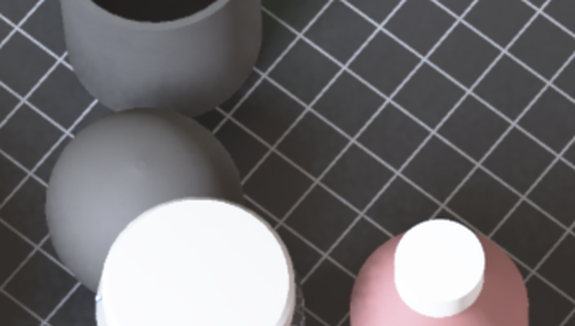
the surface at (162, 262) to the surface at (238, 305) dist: 3 cm
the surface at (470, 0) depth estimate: 223 cm
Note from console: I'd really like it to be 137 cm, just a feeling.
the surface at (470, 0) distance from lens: 223 cm
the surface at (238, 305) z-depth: 205 cm
